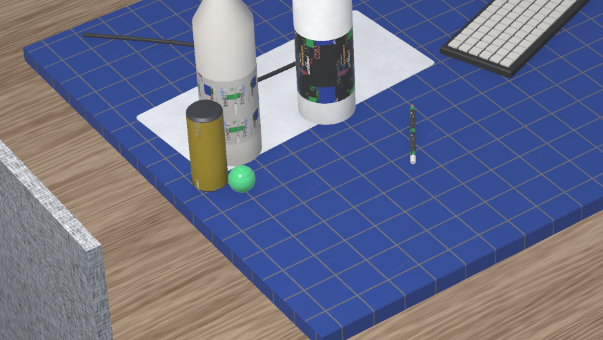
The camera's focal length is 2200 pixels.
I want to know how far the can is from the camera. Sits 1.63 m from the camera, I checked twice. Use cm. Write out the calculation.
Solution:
Distance = 163.0 cm, as given
There's nothing to calculate: the depth is 163.0 cm.
